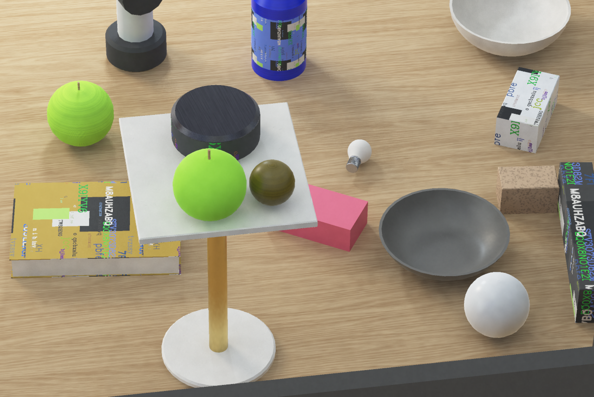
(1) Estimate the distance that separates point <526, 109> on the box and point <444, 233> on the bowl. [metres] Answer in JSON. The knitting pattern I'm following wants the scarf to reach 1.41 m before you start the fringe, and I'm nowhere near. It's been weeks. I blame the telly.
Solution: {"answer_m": 0.2}
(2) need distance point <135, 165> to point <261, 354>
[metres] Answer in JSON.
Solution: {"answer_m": 0.27}
